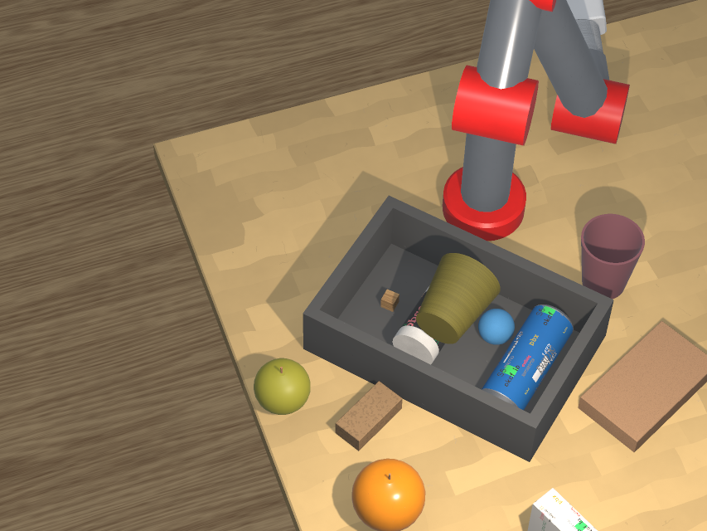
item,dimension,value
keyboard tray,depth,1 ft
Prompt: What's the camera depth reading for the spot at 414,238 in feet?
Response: ~7.1 ft

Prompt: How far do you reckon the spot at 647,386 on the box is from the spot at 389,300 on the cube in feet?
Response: ~1 ft

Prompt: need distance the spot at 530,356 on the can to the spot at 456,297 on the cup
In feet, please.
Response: ~0.4 ft

